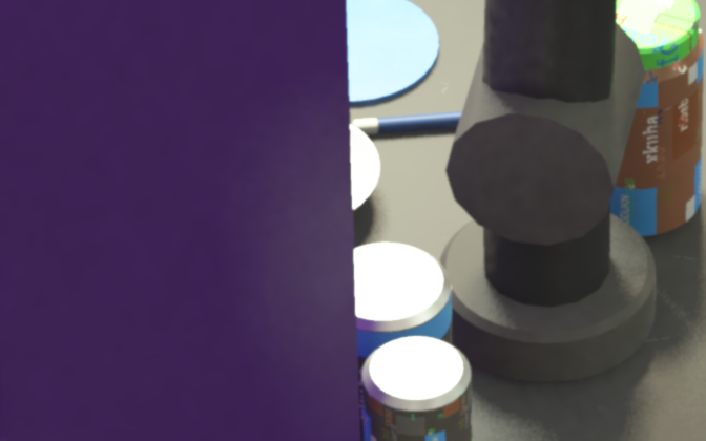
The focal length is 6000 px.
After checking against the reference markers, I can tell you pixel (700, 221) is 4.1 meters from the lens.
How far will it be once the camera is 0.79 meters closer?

3.31 meters

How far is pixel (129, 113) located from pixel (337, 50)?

0.15 meters

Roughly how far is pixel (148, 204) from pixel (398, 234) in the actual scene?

0.63 meters

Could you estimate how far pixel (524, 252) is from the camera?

3.94 meters

